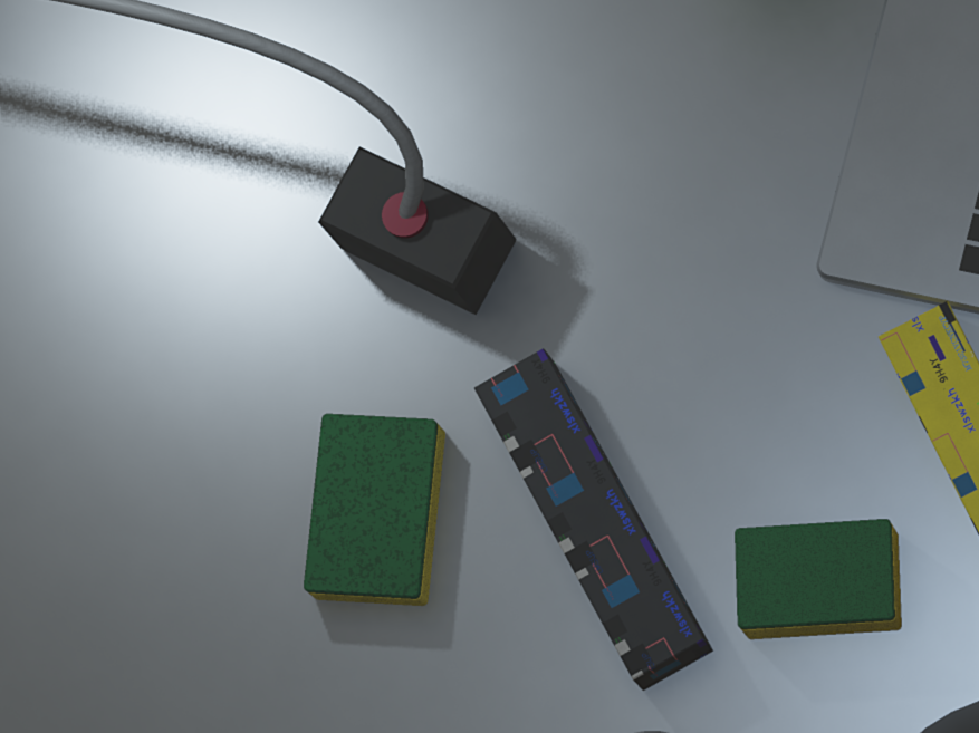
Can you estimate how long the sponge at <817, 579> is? roughly 0.09 m
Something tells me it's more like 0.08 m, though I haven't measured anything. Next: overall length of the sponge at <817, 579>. roughly 0.09 m
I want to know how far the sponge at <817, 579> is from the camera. roughly 3.27 m
